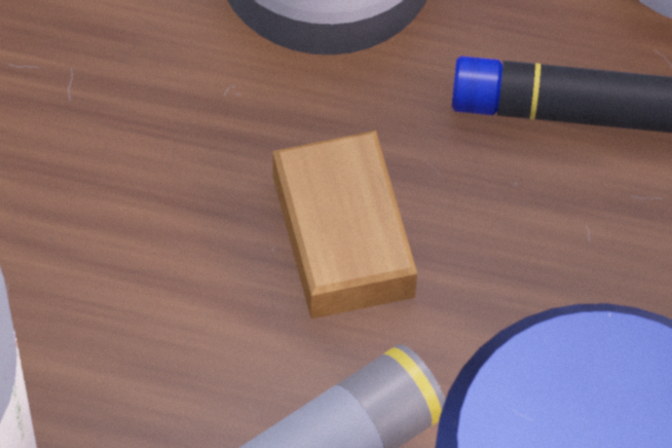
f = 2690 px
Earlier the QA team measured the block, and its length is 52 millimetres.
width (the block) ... 33 millimetres
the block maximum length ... 52 millimetres
